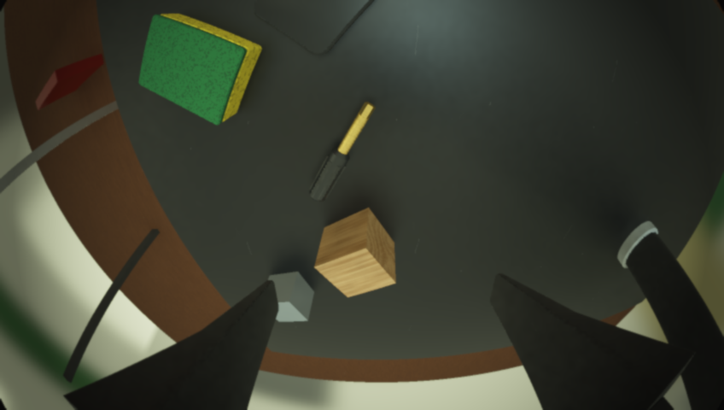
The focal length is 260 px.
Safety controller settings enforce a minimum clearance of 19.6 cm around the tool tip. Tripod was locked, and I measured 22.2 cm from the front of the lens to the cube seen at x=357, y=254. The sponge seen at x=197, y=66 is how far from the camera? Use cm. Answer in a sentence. The range from the camera to the sponge seen at x=197, y=66 is 14.9 cm.
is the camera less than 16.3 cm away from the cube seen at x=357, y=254 no
